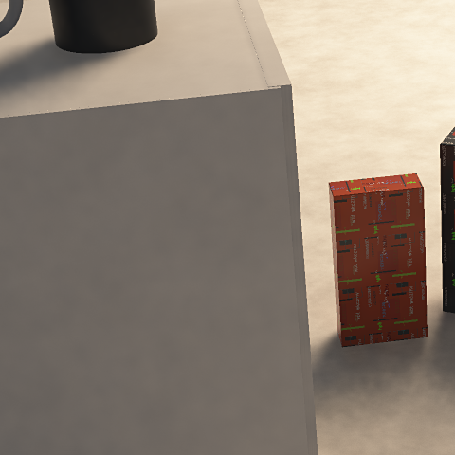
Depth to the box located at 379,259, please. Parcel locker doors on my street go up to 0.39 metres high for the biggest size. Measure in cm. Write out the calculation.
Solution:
Physical span ≈ 18.9 cm
Endpoints: (375, 177), (385, 341)
Apparent span = sqrt((385 - 375)^2 + (341 - 177)^2) = 164 px
Focal length ≈ 1280 px
Depth = focal length * physical span / apparent span = 1280 * 18.9 / 164 = 147.5 cm
